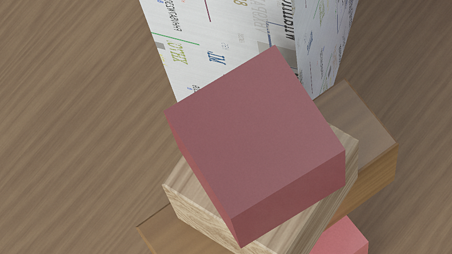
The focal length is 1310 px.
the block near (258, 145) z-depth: 38.6 cm.
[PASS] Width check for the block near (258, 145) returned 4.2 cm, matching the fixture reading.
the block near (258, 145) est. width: 4.2 cm.
